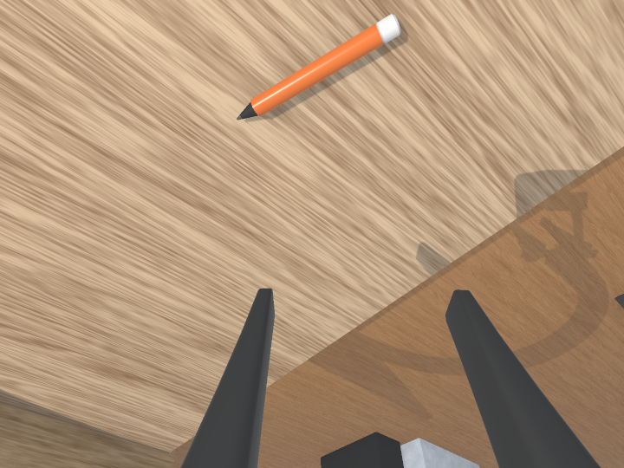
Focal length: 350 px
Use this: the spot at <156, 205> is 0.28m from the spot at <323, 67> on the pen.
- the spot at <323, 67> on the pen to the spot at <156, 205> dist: 0.28m
